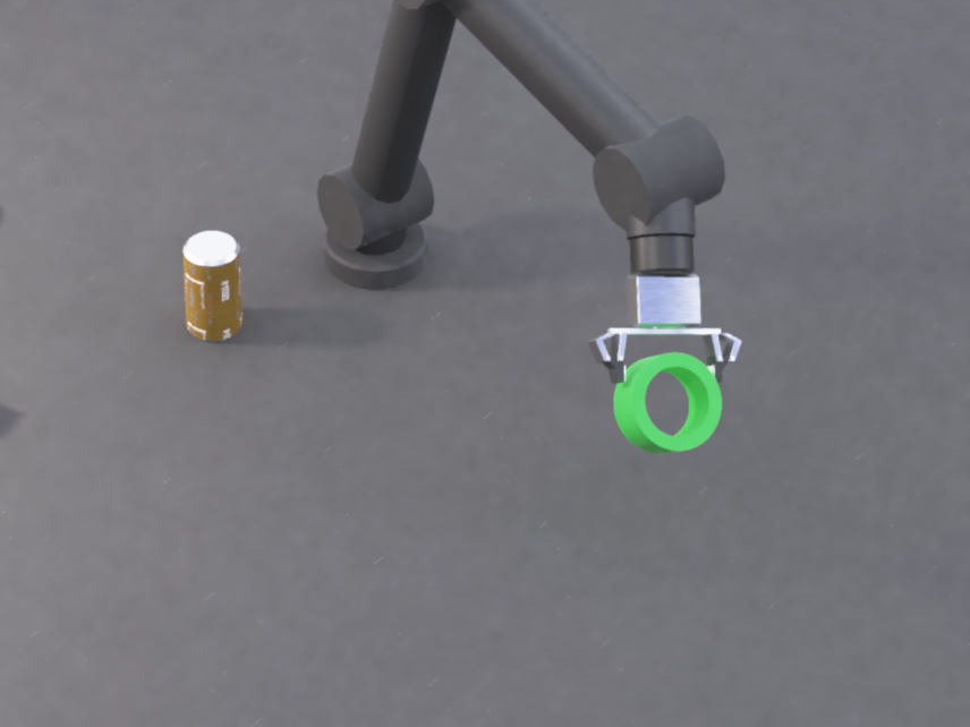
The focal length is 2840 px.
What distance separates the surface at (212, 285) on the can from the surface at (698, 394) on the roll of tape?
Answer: 0.61 meters
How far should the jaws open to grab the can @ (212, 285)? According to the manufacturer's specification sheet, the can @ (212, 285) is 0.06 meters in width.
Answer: 0.06 meters
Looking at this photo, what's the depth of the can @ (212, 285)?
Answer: 3.06 meters
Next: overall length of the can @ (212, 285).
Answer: 0.12 meters
